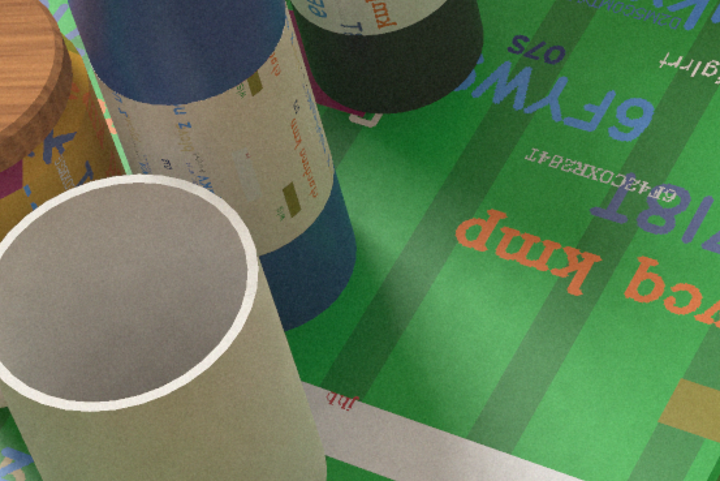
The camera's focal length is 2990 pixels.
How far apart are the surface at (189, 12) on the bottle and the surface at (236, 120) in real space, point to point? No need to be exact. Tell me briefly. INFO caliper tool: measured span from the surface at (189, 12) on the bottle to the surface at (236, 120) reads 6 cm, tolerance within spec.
It's 6 cm, as stated.

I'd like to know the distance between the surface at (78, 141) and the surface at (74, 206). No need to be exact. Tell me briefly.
It comes to 4 cm.

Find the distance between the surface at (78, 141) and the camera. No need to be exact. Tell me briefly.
115 cm.

